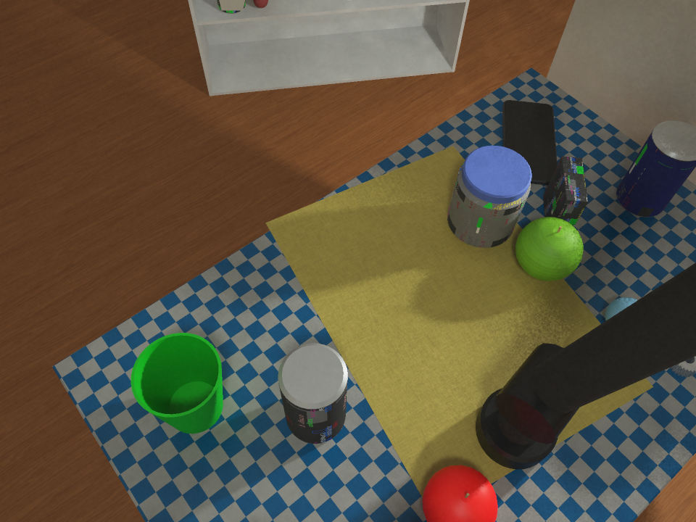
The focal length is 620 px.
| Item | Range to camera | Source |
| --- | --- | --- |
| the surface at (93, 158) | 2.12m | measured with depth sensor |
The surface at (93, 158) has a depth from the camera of 2.12m.
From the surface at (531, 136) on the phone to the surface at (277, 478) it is 0.68m.
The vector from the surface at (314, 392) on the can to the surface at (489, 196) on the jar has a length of 0.36m.
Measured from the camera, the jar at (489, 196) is 0.83m away.
